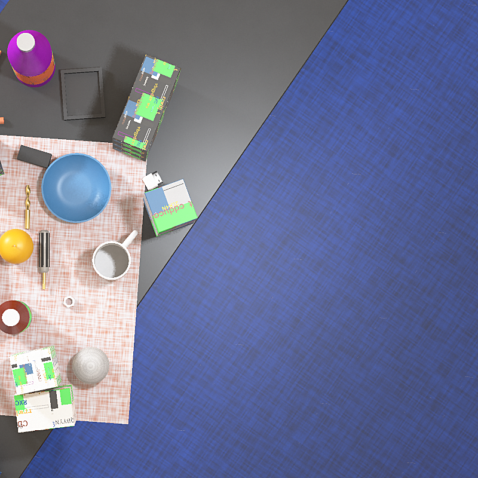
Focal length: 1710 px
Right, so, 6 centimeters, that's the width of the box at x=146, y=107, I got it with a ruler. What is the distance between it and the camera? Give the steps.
Physical size ~ 6.0 cm, as given
Edge pixels: (127, 100), (163, 115)
Apparent size = sqrt((163 - 127)**2 + (115 - 100)**2) = 39 px
Distance from the camera = focal length * physical size / apparent size = 1710 * 6.0 / 39 = 263.1 cm
